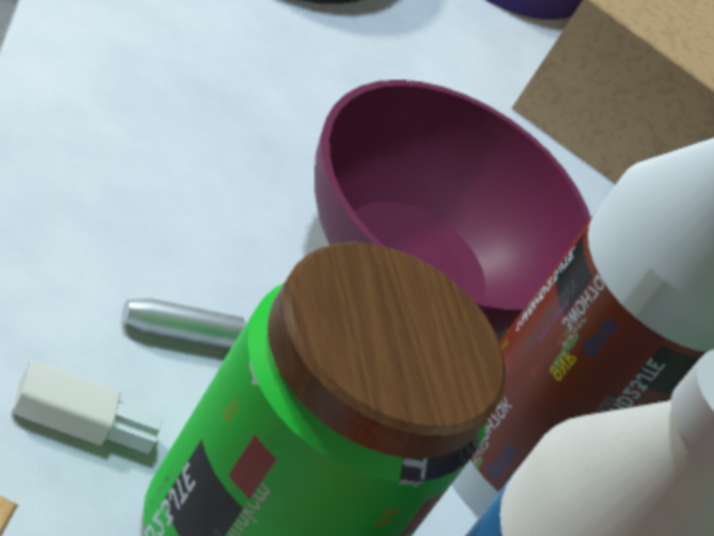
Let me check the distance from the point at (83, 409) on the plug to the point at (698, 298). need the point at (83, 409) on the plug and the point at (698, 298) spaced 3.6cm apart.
roughly 19.6cm
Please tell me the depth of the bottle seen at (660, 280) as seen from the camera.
roughly 64.9cm
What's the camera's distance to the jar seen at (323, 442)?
roughly 58.9cm
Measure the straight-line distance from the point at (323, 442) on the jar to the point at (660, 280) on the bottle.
roughly 12.7cm
